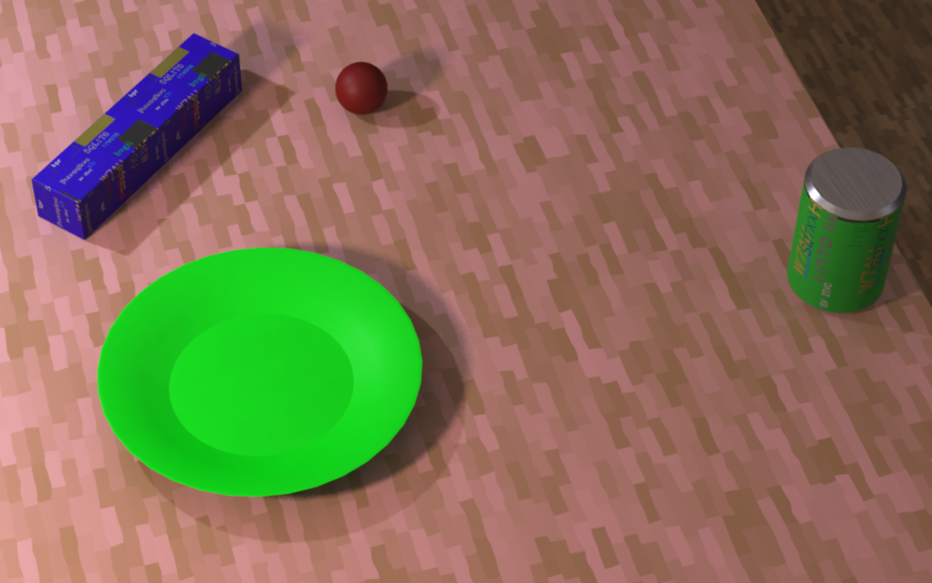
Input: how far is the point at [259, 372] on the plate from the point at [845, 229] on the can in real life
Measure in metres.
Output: Around 0.44 metres.
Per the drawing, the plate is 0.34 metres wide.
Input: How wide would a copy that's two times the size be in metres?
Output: 0.68 metres.
